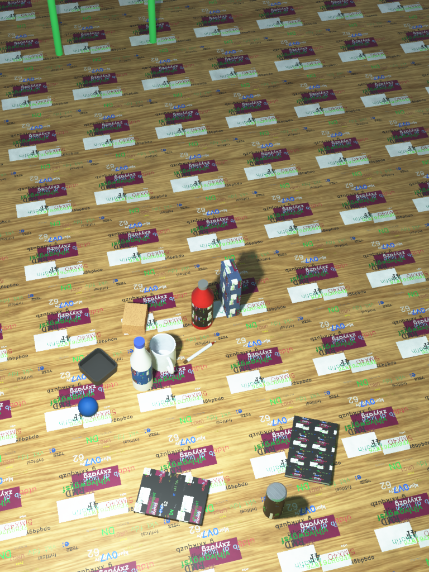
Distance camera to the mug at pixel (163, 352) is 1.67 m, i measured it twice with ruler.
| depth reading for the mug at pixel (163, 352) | 1.67 m |
